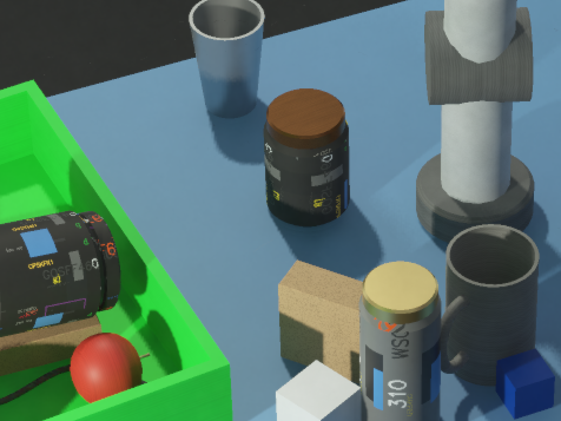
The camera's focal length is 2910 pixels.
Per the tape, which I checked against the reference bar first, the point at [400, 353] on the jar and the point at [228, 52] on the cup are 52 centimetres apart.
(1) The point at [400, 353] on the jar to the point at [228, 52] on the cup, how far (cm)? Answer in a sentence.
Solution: It comes to 52 centimetres.
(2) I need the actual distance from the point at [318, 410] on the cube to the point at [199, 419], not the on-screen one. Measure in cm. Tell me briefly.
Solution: 12 centimetres
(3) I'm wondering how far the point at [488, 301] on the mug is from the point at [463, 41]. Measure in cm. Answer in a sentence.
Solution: I get 26 centimetres.
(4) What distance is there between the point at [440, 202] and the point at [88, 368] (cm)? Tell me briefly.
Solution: Straight line: 43 centimetres.
